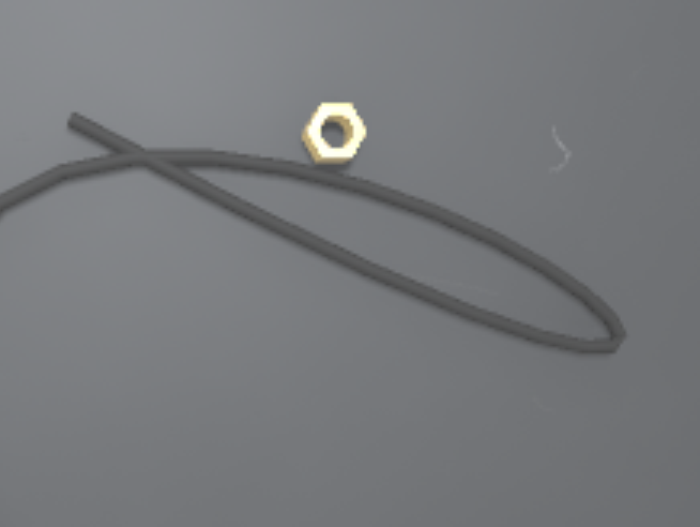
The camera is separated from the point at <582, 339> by 21.7 cm.
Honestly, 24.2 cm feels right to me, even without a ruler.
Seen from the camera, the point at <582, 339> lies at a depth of 21.7 cm.
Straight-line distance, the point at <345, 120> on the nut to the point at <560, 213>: 6.4 cm.
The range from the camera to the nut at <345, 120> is 19.3 cm.
